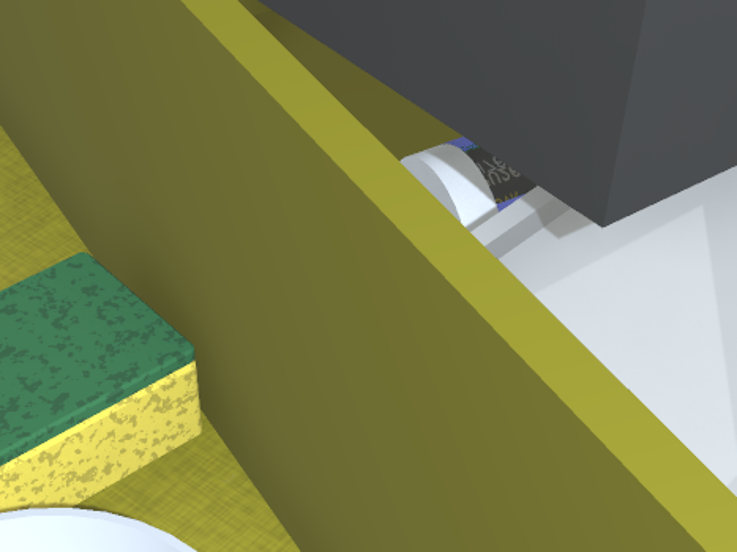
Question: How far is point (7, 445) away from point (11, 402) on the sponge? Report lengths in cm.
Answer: 1.9 cm

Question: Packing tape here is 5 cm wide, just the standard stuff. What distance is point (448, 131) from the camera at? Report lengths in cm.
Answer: 72.3 cm

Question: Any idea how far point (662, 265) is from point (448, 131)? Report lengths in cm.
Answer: 16.7 cm

